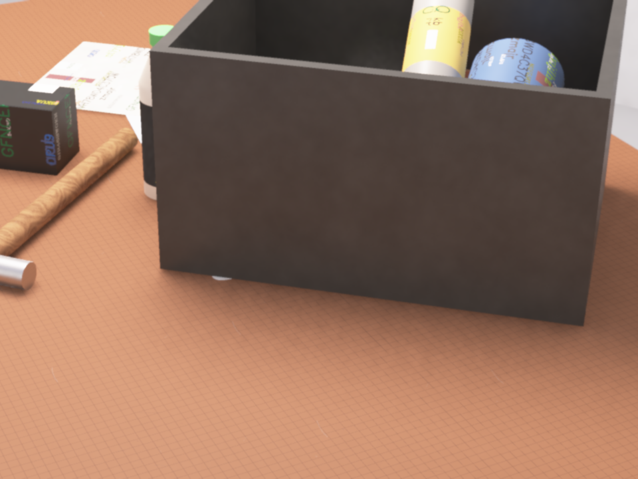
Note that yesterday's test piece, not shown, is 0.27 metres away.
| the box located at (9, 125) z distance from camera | 1.49 metres |
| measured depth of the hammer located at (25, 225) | 1.36 metres |
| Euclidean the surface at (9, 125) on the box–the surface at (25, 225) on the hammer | 0.17 metres |
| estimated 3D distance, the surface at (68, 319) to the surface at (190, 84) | 0.24 metres |
